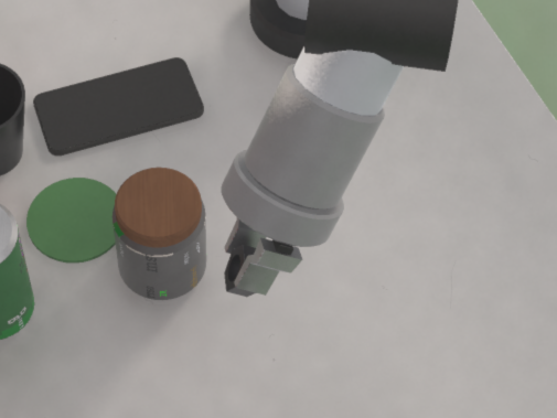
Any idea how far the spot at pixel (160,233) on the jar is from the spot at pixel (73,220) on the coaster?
Measured in 3D, the distance from the spot at pixel (160,233) on the jar to the spot at pixel (73,220) on the coaster is 14.5 cm.
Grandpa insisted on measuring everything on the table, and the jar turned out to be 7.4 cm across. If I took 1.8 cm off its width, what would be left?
That comes to 5.6 cm.
